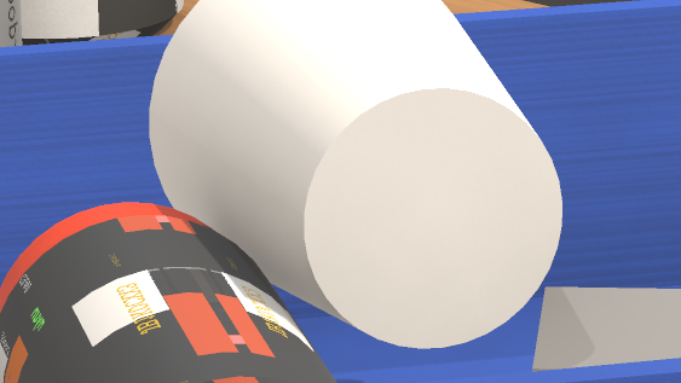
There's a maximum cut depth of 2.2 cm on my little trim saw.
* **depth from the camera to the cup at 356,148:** 86.4 cm
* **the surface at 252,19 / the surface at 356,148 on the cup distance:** 7.9 cm
